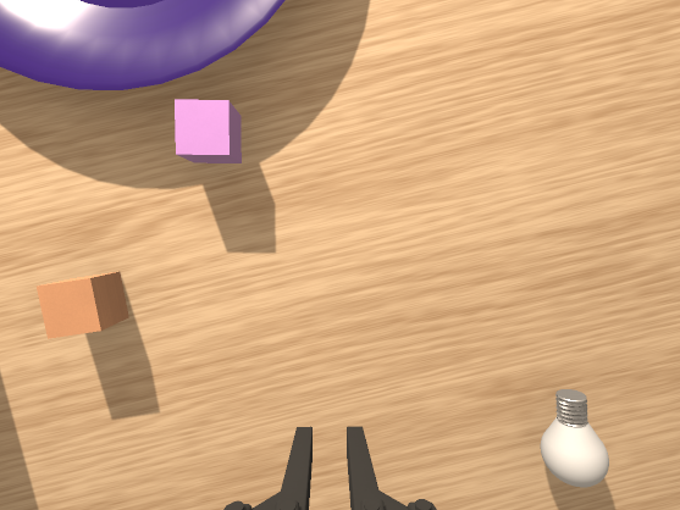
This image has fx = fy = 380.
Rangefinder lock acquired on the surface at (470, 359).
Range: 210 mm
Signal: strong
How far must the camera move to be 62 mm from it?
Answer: 148 mm
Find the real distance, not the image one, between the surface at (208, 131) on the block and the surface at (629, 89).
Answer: Roughly 215 mm
